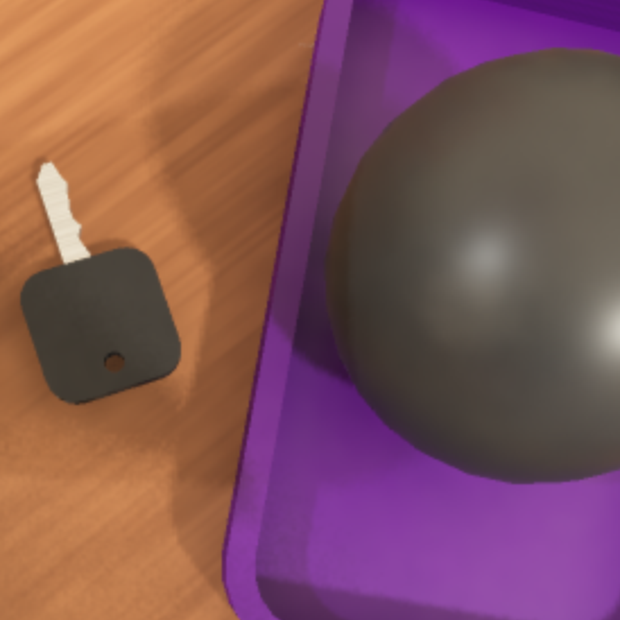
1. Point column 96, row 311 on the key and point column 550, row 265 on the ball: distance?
About 8.8 centimeters
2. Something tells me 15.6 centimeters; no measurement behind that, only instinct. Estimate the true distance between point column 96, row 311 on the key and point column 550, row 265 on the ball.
About 8.8 centimeters
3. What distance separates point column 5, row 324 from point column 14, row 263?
About 1.2 centimeters
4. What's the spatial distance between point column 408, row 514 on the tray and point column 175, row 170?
About 8.4 centimeters
